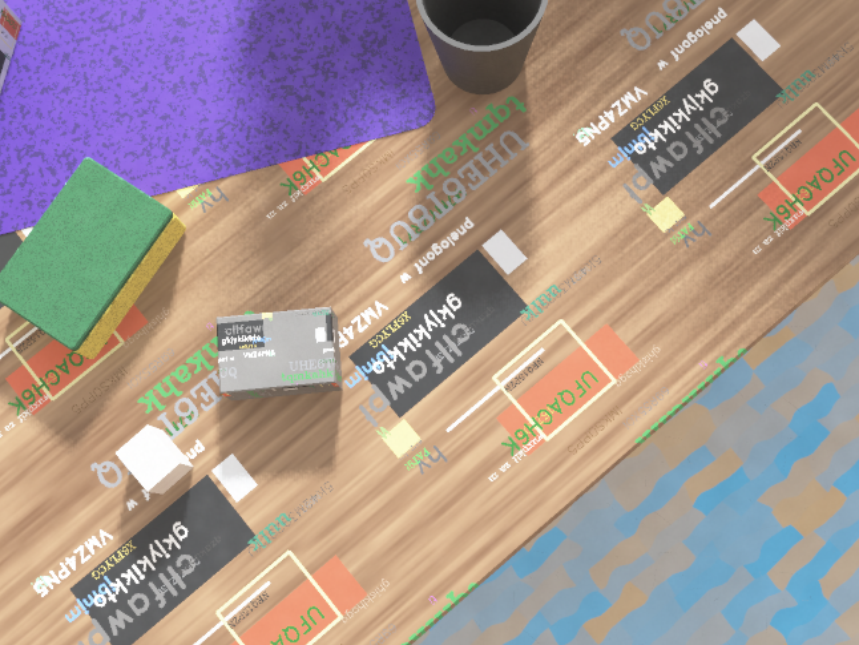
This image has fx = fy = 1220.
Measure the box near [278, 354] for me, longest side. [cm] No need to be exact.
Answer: Along its longest axis, the box near [278, 354] measures 7 centimeters.
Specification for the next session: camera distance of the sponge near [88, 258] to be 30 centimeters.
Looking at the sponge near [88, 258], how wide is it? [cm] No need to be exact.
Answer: The physical width of the sponge near [88, 258] comes out to 7 centimeters.
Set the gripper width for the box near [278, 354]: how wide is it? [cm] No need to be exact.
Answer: The span of the box near [278, 354] from edge to edge is 4 centimeters.
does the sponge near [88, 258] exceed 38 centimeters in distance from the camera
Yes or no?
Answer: yes
